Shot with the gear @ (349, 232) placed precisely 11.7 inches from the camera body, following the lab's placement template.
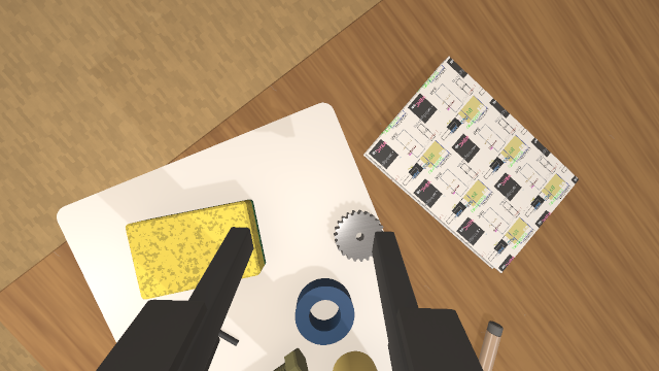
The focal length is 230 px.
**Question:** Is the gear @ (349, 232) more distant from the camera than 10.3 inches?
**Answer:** Yes

